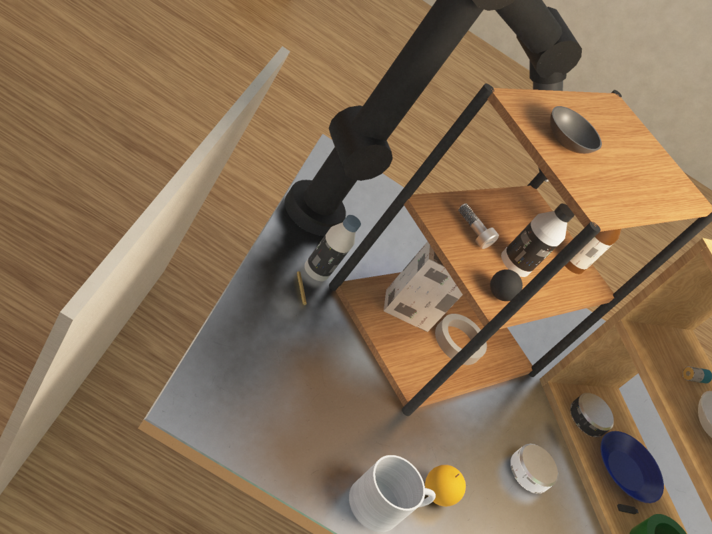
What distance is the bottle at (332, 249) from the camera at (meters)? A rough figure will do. 1.6
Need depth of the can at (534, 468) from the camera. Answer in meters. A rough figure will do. 1.6
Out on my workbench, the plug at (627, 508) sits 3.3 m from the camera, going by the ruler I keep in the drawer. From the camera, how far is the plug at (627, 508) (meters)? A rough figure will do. 3.3
